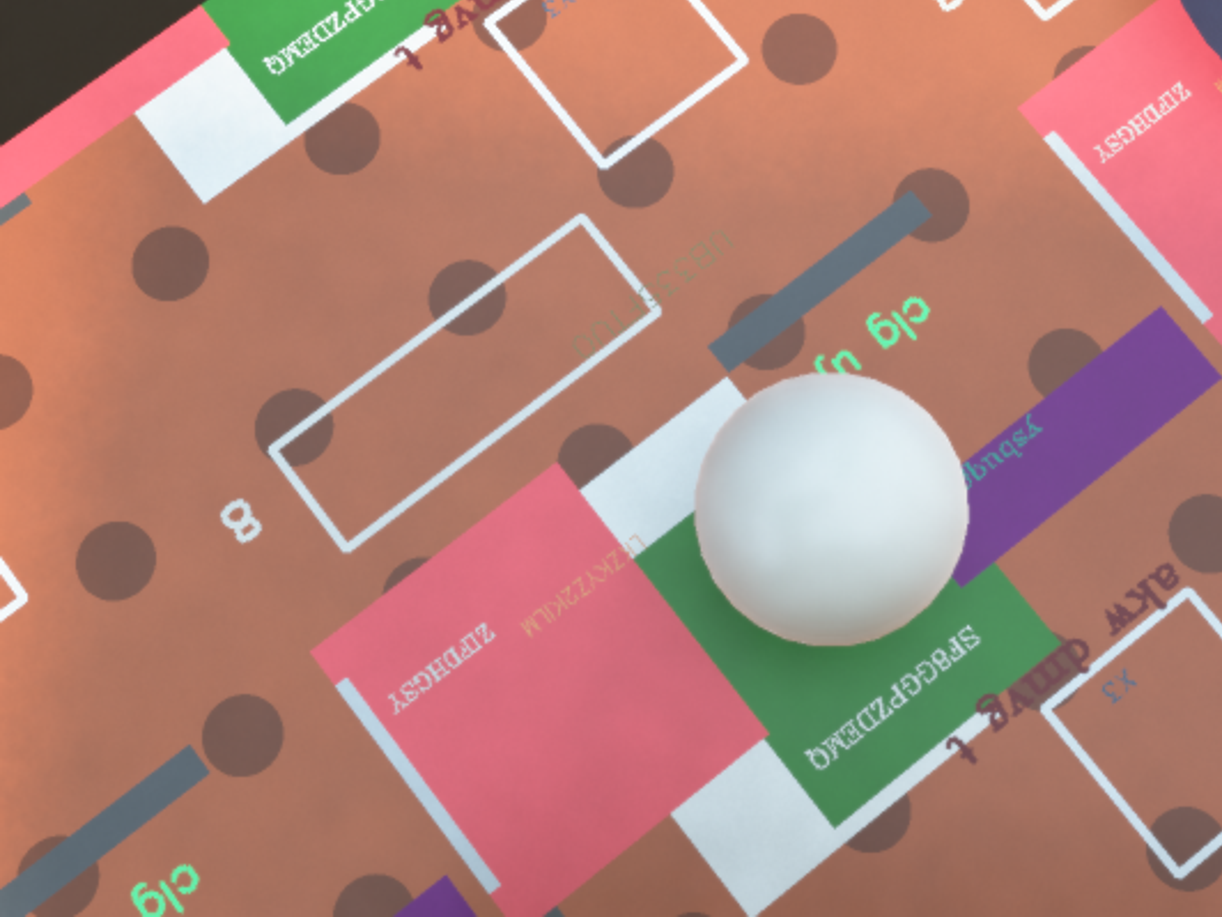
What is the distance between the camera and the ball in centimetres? Around 39.2 cm.
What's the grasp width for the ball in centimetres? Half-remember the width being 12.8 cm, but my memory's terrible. Around 5.4 cm.
